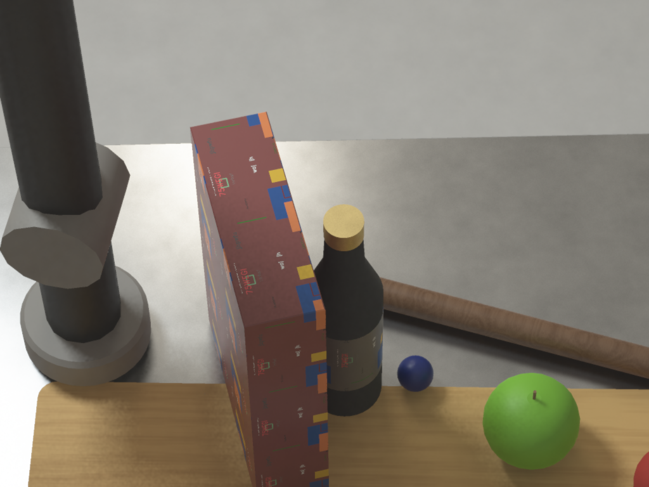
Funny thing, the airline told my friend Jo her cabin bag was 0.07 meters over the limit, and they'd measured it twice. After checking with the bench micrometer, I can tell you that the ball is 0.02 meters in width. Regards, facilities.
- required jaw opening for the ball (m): 0.02
